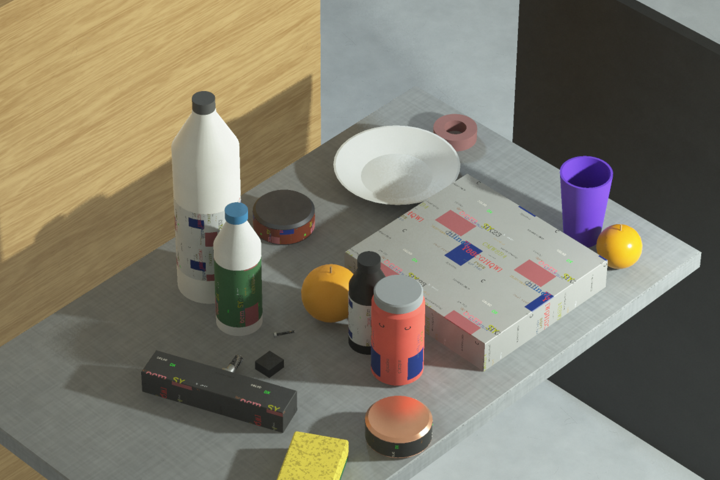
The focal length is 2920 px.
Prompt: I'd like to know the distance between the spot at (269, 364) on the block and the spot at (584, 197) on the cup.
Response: They're about 1.6 feet apart.

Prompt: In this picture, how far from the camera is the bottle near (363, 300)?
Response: Close to 12.3 feet.

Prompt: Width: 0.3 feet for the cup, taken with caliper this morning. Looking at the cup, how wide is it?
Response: 0.3 feet wide.

